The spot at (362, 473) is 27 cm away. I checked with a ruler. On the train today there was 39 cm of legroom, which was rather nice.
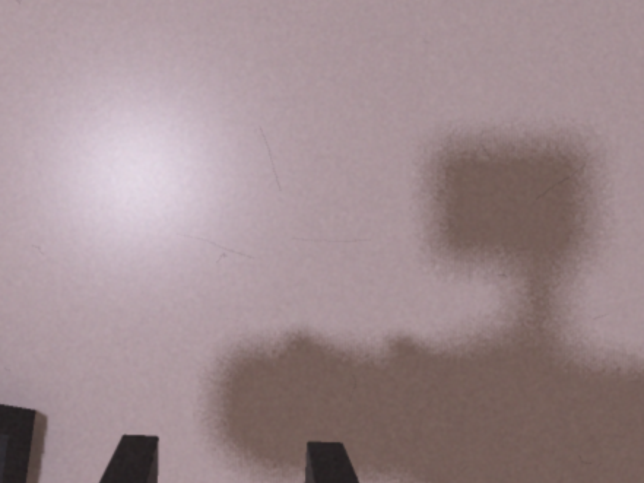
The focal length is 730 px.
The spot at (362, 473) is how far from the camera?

27 cm

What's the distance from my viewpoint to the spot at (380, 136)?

26.1 cm

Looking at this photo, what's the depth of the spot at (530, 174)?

26.6 cm

